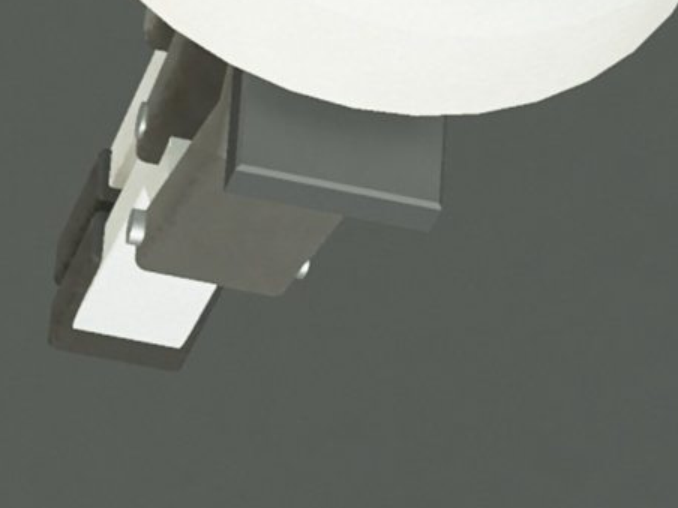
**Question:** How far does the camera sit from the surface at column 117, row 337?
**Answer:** 783mm

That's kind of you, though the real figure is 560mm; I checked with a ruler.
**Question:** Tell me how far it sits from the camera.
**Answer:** 560mm

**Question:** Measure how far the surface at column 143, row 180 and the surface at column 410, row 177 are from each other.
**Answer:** 59mm

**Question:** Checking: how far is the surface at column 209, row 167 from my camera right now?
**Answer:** 500mm

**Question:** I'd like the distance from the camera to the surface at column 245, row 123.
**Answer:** 480mm

